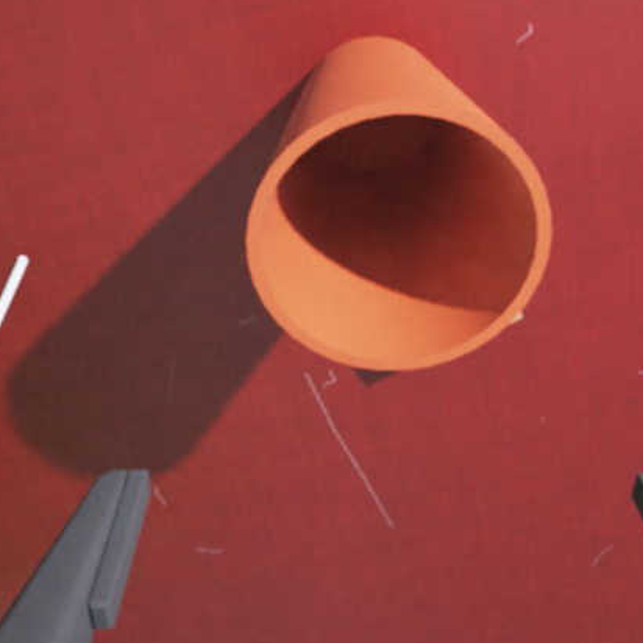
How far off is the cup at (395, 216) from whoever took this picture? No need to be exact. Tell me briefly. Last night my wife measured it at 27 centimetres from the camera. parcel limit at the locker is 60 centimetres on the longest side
Based on your figure, 27 centimetres.
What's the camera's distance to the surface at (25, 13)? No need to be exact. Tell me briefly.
It's 27 centimetres away.
